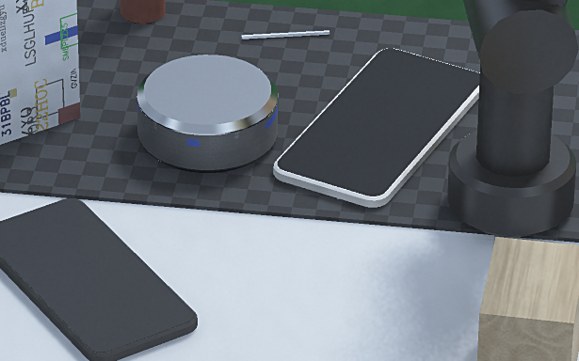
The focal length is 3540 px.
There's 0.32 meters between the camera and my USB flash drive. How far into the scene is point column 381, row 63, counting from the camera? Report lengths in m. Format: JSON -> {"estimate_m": 2.21}
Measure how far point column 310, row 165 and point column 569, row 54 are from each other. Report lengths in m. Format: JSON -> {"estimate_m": 0.19}
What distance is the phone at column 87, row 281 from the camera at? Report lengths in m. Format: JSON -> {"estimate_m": 2.03}
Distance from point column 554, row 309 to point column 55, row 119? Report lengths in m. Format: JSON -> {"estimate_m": 0.39}
